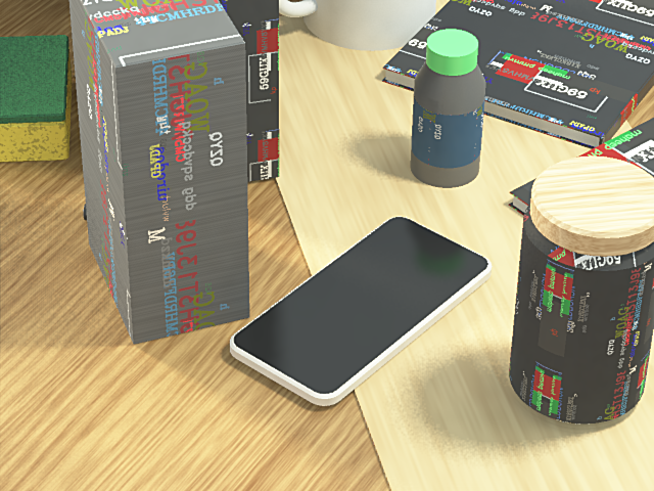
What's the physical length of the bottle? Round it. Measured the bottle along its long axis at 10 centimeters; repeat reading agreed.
10 centimeters, going by the figure you gave.

